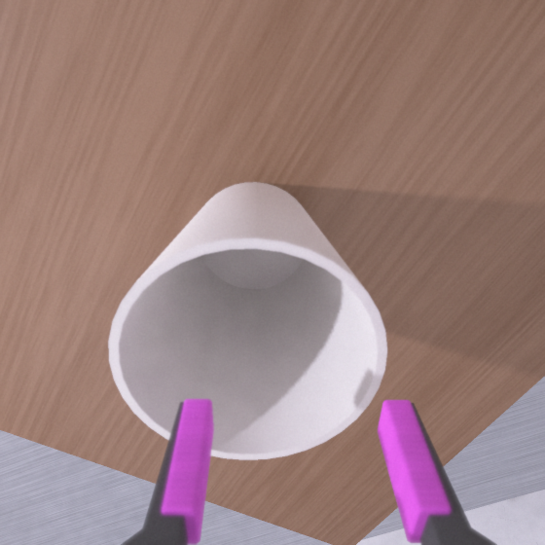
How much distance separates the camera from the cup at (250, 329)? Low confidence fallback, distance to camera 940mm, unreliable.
206mm
